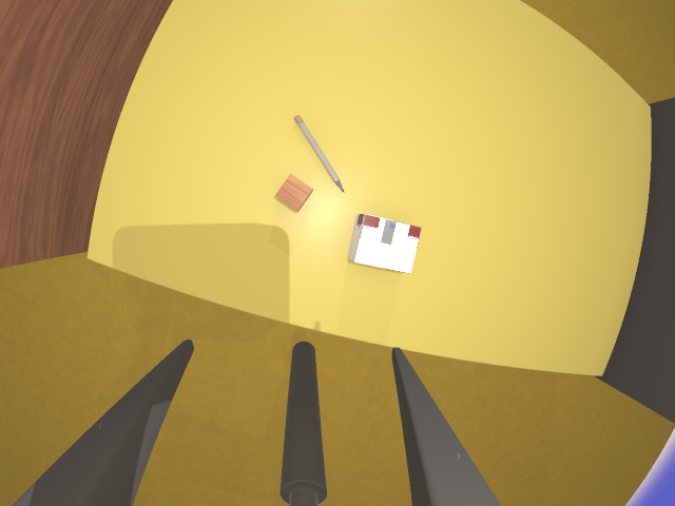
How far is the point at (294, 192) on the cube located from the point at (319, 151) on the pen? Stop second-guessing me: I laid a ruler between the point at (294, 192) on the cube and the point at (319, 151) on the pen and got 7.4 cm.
7.4 cm

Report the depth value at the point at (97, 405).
113 cm

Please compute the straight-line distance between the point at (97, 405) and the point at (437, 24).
192.4 cm

